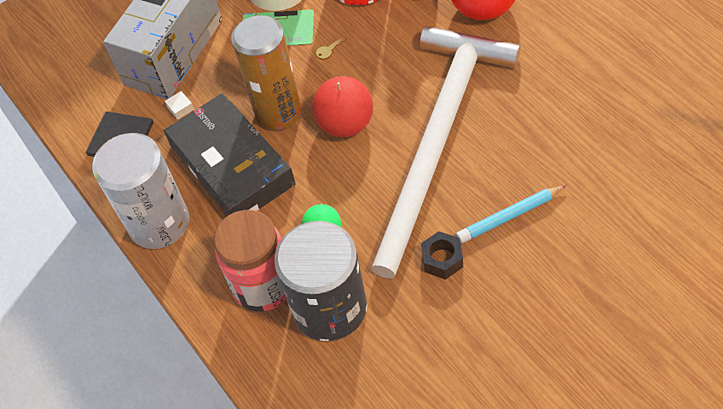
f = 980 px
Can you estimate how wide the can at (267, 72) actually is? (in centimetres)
5 cm
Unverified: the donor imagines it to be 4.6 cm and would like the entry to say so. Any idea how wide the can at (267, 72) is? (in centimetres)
5 cm
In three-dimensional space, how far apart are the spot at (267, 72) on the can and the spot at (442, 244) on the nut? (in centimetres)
24.9 cm
